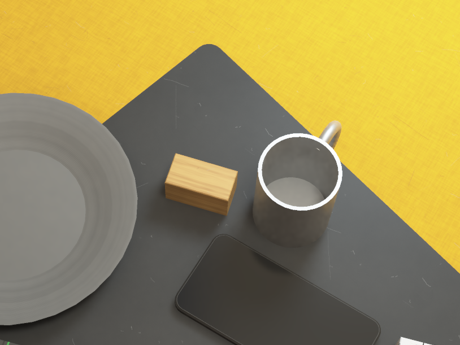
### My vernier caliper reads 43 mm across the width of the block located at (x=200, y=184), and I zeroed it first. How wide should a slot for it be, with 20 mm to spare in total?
63 mm.

